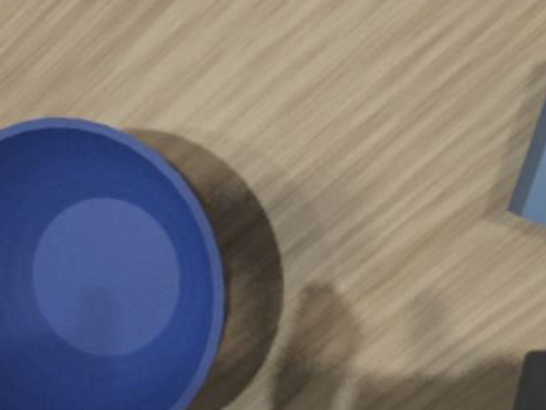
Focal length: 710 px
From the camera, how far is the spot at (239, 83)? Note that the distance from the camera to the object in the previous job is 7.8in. 9.2in.
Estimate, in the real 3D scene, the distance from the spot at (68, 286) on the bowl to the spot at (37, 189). 1.4in.
